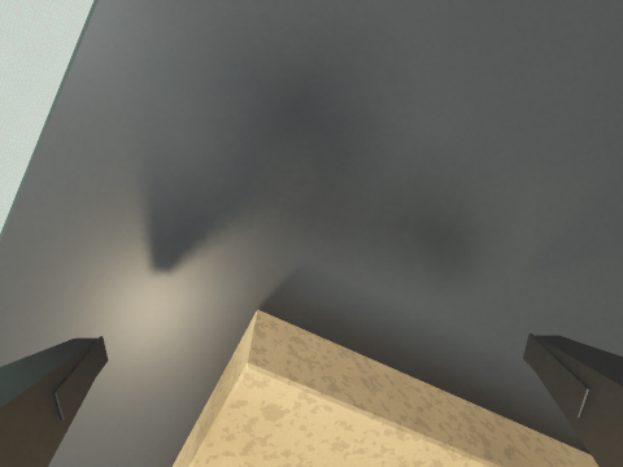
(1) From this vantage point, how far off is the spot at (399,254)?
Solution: The spot at (399,254) is at a depth of 10.3 cm.
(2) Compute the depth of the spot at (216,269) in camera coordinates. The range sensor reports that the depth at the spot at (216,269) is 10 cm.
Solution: The depth of the spot at (216,269) is 10 cm.
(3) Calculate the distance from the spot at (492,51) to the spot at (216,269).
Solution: Going straight from the spot at (492,51) to the spot at (216,269) covers 9 cm.
